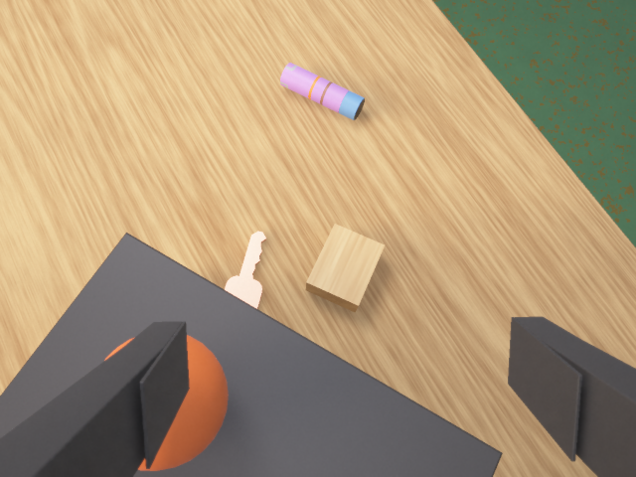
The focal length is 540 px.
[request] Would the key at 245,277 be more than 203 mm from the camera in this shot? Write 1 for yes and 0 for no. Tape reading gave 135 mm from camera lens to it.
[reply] 0
